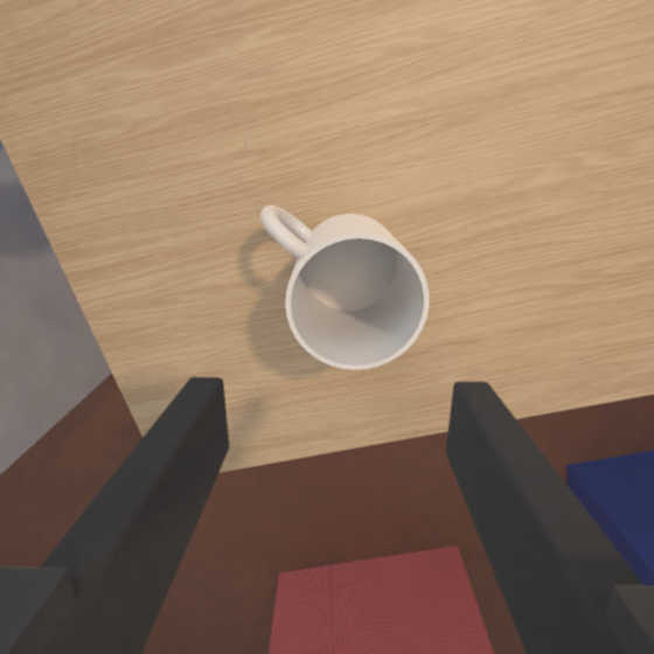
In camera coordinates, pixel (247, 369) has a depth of 14.6 in.
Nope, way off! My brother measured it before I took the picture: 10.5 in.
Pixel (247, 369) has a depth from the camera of 10.5 in.
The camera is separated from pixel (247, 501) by 40.1 in.
